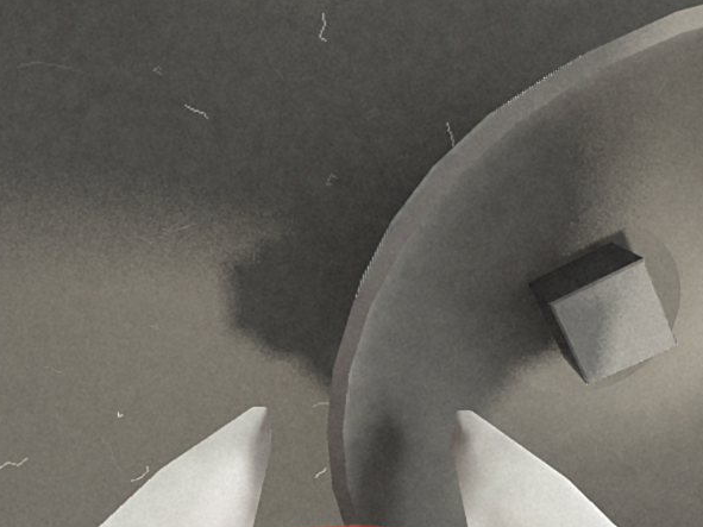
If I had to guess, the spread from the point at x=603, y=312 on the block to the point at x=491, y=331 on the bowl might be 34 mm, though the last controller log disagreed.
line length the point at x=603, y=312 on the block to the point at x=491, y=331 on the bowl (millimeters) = 33
